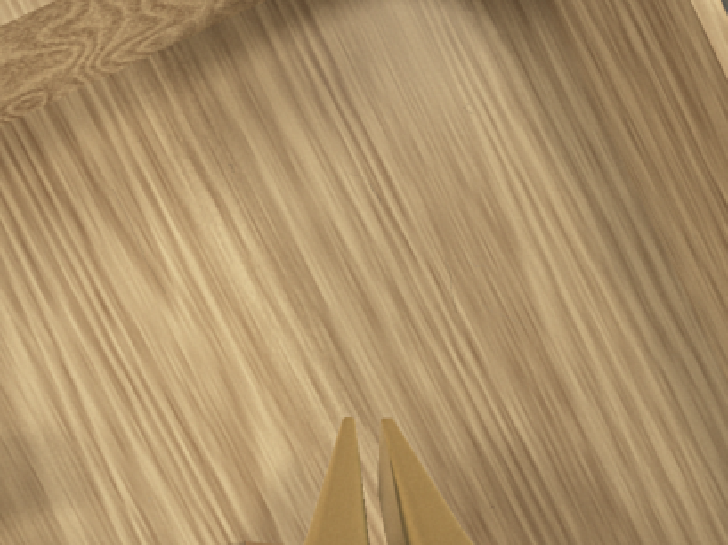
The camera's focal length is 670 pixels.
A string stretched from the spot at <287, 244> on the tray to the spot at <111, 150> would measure 4.5 cm.
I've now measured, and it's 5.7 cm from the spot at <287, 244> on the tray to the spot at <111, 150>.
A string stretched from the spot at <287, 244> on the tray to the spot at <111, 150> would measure 5.7 cm.
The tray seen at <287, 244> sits 19.4 cm from the camera.
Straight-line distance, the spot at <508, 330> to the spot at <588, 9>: 9.3 cm.
